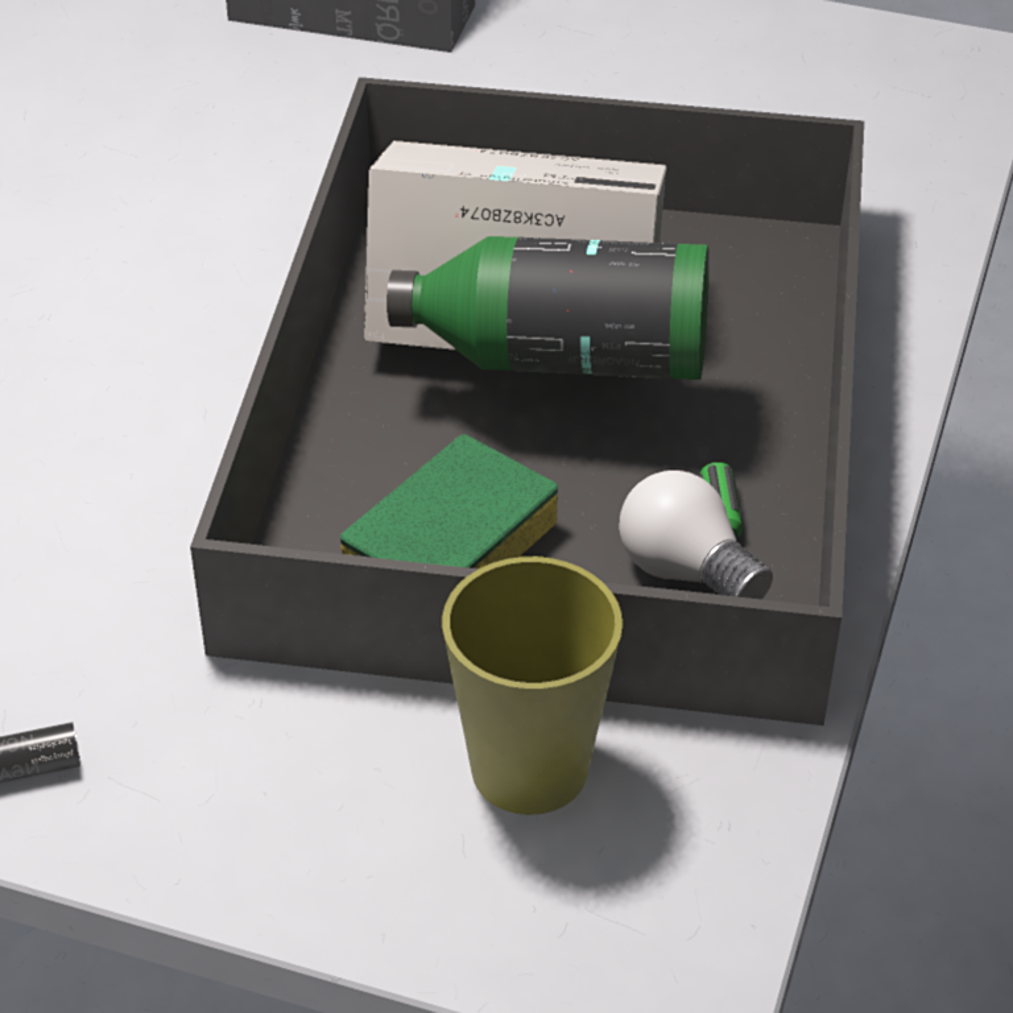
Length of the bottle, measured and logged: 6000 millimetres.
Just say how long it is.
That 6000 millimetres doesn't fit this picture. I'd estimate 167 millimetres.
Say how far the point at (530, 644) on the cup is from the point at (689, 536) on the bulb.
110 millimetres
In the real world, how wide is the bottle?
68 millimetres
